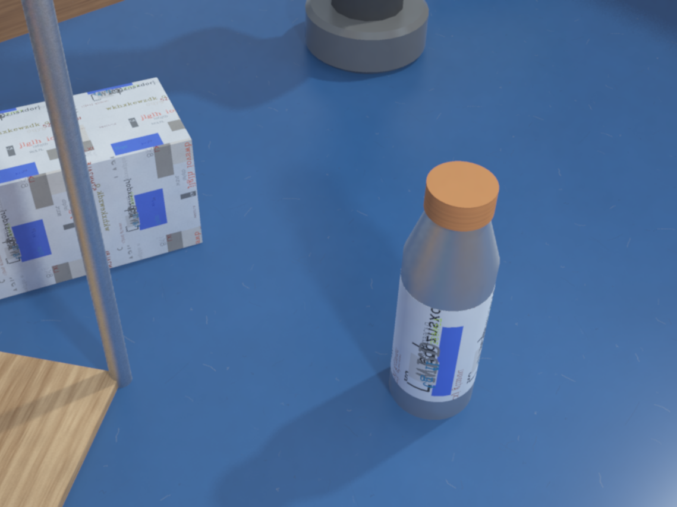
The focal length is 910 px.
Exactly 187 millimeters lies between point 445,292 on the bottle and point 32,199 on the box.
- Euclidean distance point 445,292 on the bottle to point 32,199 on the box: 187 millimeters
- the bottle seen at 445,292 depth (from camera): 326 millimeters
